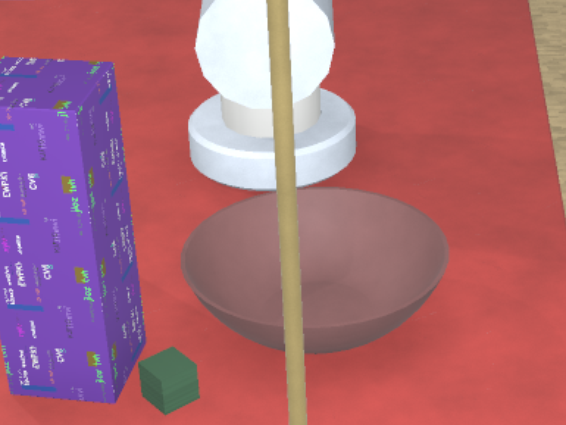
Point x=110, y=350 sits 86.9 cm from the camera.
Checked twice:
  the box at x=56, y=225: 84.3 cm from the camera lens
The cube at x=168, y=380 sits 88.2 cm from the camera.
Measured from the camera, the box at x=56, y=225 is 84.3 cm away.
